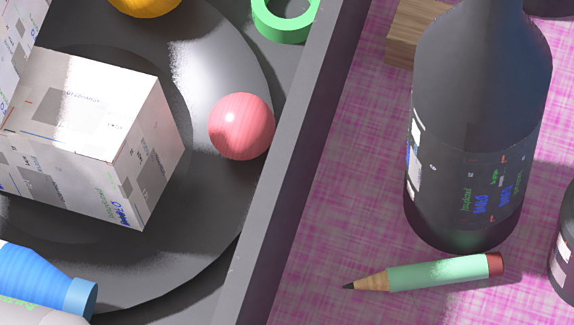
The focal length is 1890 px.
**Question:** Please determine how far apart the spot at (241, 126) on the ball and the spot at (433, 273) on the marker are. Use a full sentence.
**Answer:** From the spot at (241, 126) on the ball to the spot at (433, 273) on the marker it is 150 mm.

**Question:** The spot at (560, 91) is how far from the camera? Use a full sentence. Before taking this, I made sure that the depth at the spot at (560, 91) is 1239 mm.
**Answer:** The spot at (560, 91) sits 1239 mm from the camera.

